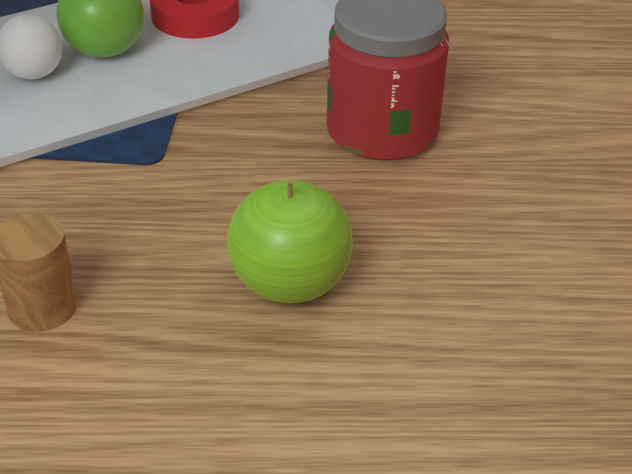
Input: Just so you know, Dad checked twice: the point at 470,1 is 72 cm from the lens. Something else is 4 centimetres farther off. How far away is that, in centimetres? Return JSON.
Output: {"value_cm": 76}
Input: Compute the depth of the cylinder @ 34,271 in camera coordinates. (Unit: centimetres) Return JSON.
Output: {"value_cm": 45.9}
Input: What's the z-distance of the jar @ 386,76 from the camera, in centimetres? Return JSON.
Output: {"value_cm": 54.2}
